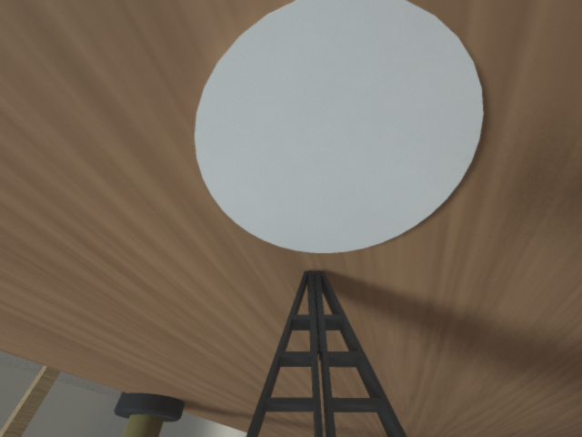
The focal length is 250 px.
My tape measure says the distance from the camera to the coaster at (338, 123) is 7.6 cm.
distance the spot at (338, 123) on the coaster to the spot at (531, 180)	7.8 cm.
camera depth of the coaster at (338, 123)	7.6 cm.
